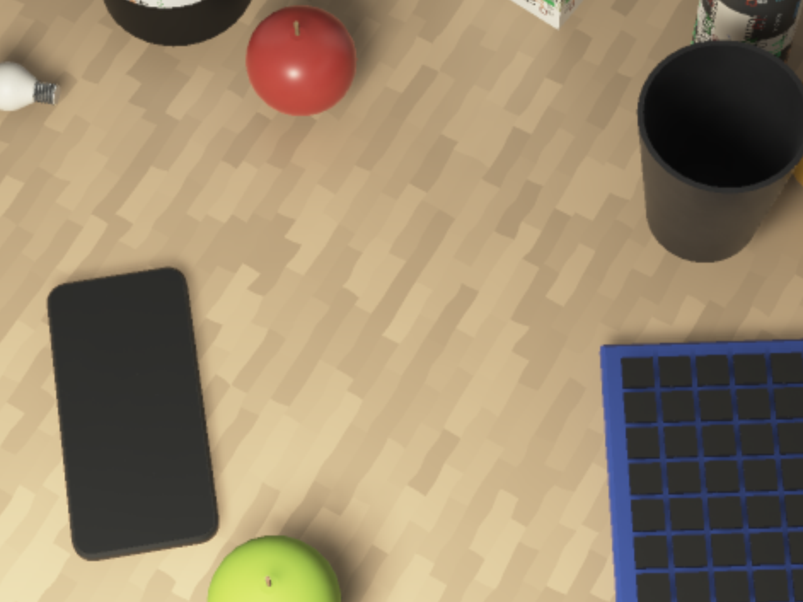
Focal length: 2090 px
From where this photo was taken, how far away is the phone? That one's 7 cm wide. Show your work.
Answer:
Physical size: about 7.0 cm, as given
Endpoints: (61, 423), (203, 404)
Size in the image = sqrt((203 - 61)^2 + (423 - 404)^2) = 143 px
Distance = focal length * physical size / size in the image = 2090 * 7.0 / 143 = 102.3 cm
